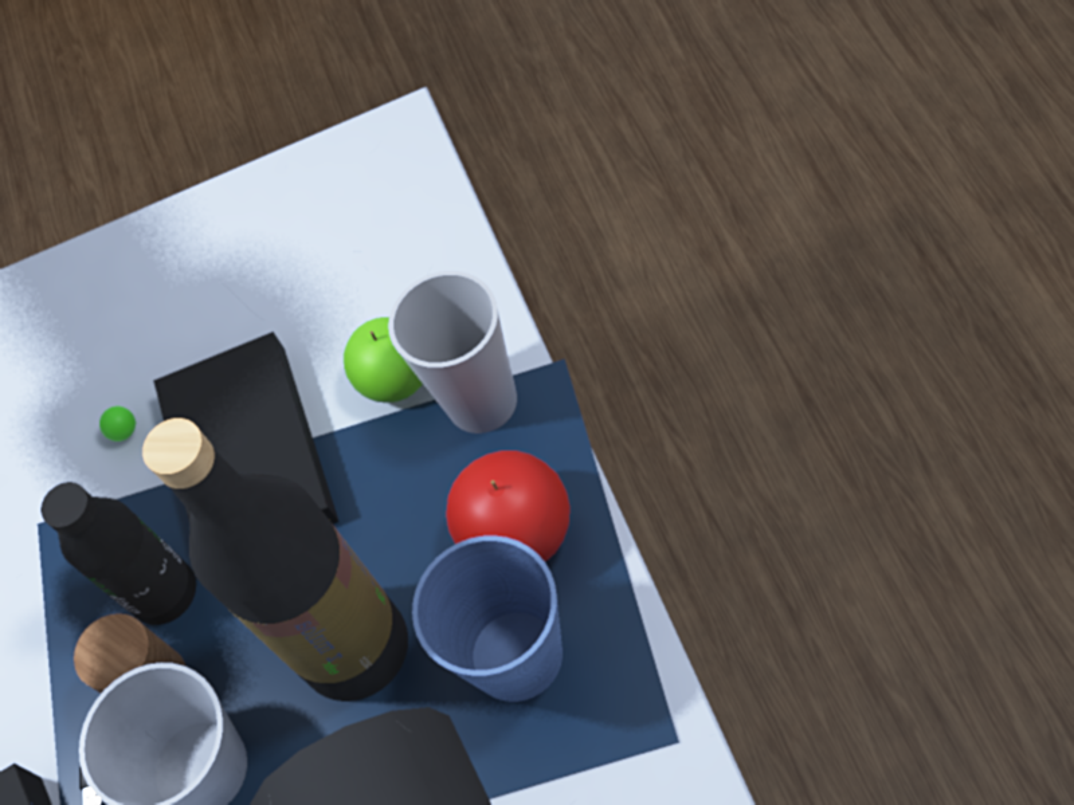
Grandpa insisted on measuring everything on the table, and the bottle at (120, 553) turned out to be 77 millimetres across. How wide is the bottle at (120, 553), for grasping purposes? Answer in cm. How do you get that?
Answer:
Physical span = 7.7 cm (as stated)
So the width is 7.7 cm.
